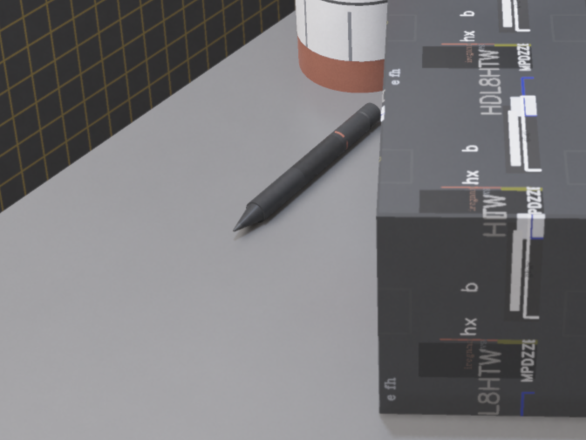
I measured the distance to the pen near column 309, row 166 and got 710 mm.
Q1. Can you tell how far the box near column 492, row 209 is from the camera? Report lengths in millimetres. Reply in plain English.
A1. The range from the camera to the box near column 492, row 209 is 549 mm.

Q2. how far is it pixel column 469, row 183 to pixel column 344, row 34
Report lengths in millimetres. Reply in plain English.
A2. The segment joining pixel column 469, row 183 and pixel column 344, row 34 has a length of 207 mm.

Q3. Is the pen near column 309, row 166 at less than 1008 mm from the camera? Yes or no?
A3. Yes.

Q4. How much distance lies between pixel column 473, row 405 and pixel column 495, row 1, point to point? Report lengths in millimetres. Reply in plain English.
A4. The direct distance between pixel column 473, row 405 and pixel column 495, row 1 works out to 160 mm.

